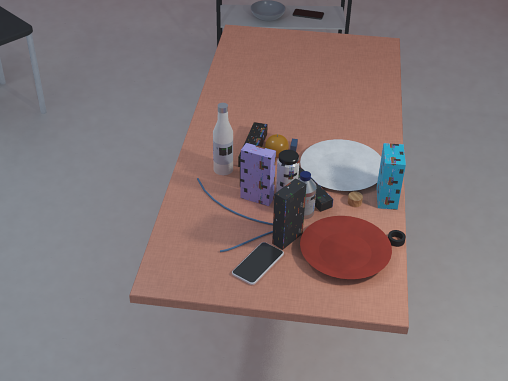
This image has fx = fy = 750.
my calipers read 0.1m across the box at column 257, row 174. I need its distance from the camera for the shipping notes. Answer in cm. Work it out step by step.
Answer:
Actual size: about 10.0 cm, as given
Edges: (240, 173), (274, 175)
Apparent size = sqrt((274 - 240)^2 + (175 - 173)^2) = 34 px
Distance from the camera = focal length * actual size / apparent size = 750 * 10.0 / 34 = 220.6 cm
